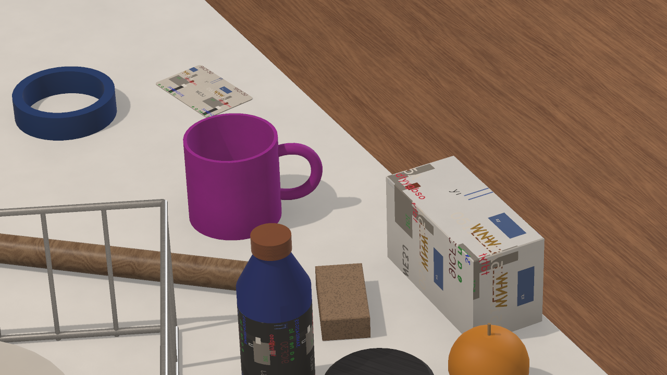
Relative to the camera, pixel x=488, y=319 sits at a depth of 1.68 m.
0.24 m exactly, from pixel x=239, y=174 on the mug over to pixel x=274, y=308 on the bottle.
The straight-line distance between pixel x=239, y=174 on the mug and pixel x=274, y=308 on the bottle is 0.24 m.
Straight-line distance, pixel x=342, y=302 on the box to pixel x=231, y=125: 0.22 m.
